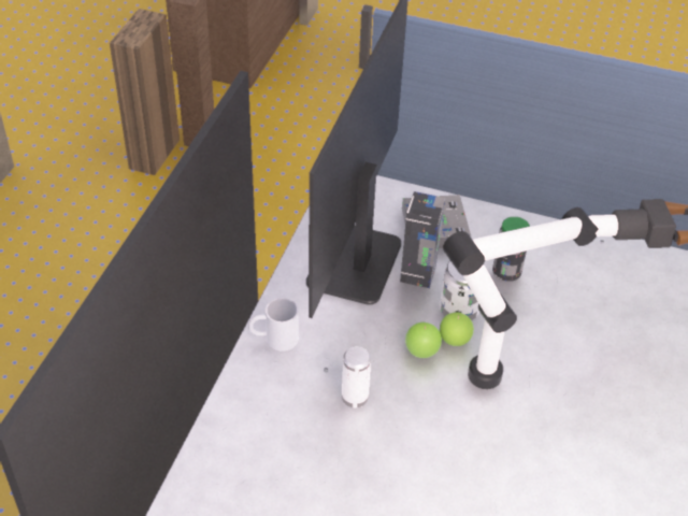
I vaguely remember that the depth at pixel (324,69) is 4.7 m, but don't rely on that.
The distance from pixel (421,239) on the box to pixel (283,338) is 0.36 m.
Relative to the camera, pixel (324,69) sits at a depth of 4.21 m.
